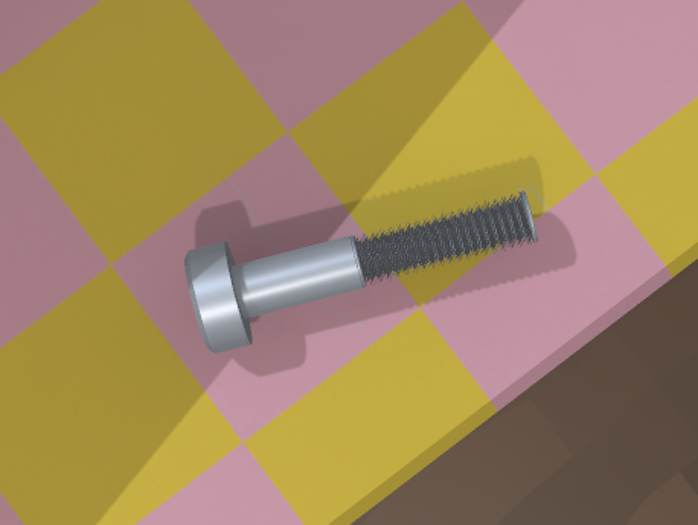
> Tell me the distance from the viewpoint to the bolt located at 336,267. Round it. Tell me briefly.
I'd say 31 centimeters.
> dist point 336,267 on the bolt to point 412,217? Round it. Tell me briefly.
About 2 centimeters.
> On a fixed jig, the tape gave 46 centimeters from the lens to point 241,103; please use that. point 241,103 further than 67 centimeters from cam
no
